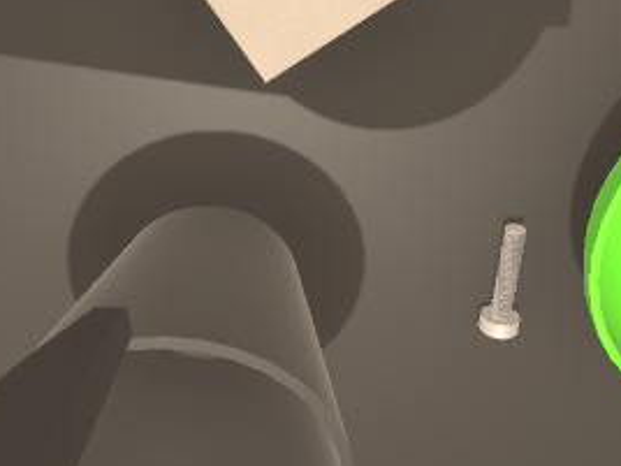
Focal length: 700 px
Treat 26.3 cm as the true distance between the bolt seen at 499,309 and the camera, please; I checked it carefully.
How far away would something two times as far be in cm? 52.6 cm
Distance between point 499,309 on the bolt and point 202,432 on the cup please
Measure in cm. about 11.3 cm
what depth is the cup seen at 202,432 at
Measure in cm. about 24.7 cm
